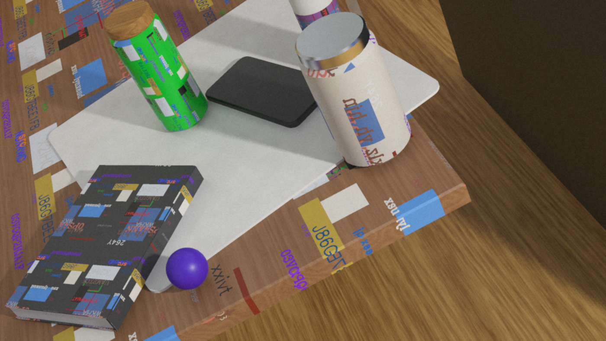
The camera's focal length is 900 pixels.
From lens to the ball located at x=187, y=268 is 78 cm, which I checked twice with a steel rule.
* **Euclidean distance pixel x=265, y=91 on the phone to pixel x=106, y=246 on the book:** 24 cm
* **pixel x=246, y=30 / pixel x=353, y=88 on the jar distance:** 36 cm
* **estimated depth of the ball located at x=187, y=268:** 78 cm
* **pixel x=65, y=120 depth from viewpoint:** 110 cm
